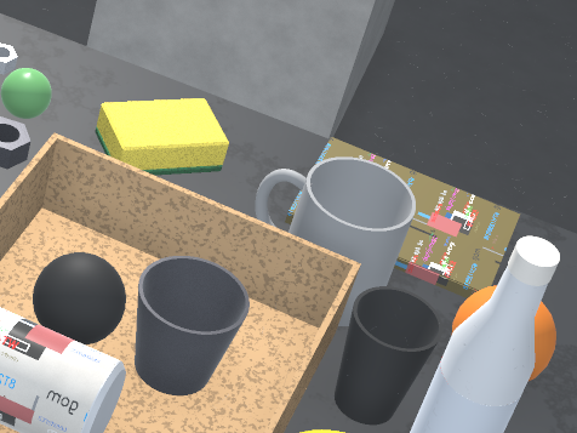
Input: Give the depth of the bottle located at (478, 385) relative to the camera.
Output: around 4.3 feet
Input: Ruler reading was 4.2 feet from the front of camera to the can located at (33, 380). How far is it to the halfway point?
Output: 2.1 feet
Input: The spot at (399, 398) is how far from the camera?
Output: around 4.6 feet
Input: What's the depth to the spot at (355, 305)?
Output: around 4.6 feet
